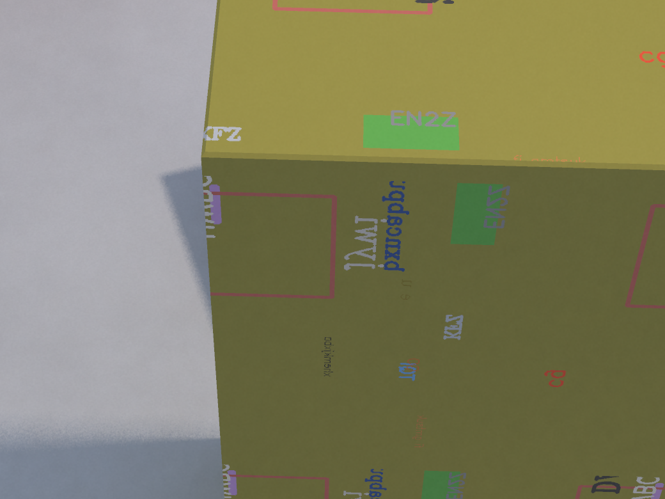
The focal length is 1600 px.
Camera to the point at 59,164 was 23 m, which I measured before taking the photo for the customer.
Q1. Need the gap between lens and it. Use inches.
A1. 23 m can't be right. It looks like about 22.8 inches.

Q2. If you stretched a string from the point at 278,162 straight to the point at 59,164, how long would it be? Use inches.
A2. 10.9 inches

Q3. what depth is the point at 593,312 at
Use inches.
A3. 13.9 inches

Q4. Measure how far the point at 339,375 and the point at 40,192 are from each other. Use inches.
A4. 9 inches

